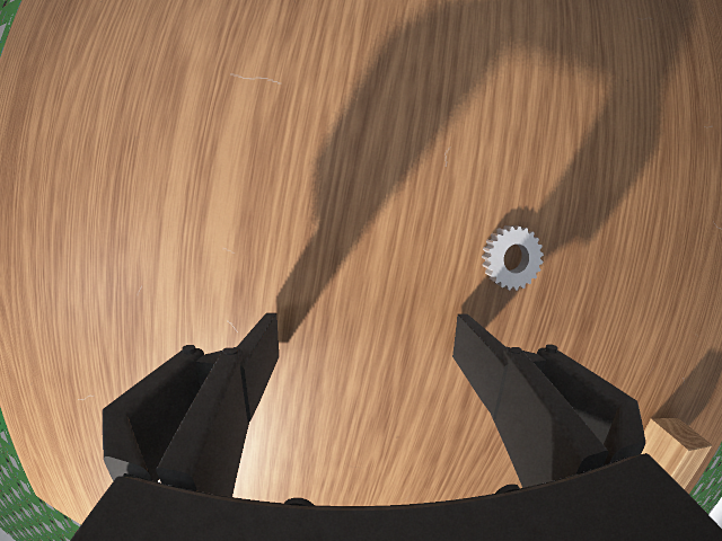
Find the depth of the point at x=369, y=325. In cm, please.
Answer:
15.6
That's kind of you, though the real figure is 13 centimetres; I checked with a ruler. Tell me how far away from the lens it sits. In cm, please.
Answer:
13
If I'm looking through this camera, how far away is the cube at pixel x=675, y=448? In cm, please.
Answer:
11.7
